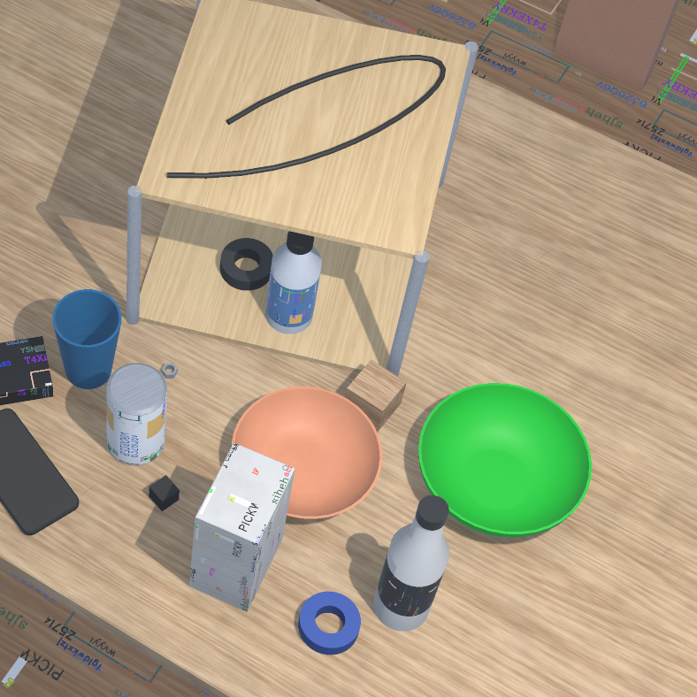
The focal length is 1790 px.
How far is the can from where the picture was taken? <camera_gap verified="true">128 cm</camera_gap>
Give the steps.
Depth = 128.0 cm (from the question)
So the depth is 128.0 cm.
